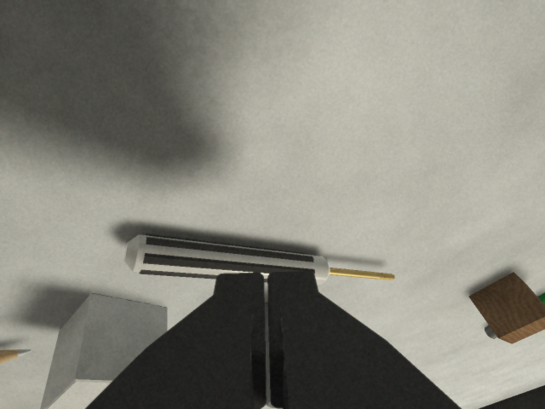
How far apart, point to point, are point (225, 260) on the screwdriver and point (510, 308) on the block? 7.3 inches.
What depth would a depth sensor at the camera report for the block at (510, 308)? 7.7 inches.
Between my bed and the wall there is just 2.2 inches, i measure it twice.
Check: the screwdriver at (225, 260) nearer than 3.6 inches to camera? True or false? False.
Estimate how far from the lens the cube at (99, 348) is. 4.4 inches.
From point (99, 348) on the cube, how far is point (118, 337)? 0.3 inches.
